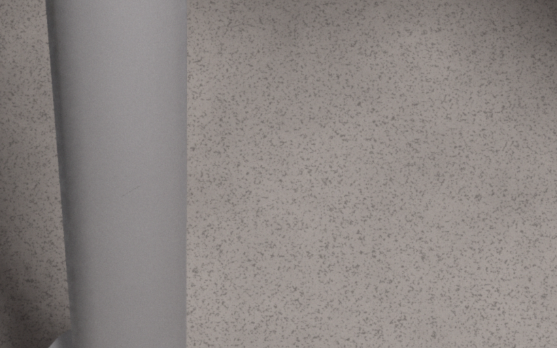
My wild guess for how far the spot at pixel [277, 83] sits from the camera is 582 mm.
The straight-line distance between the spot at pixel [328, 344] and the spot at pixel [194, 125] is 136 mm.
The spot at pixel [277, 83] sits 1263 mm from the camera.
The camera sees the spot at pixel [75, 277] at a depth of 870 mm.
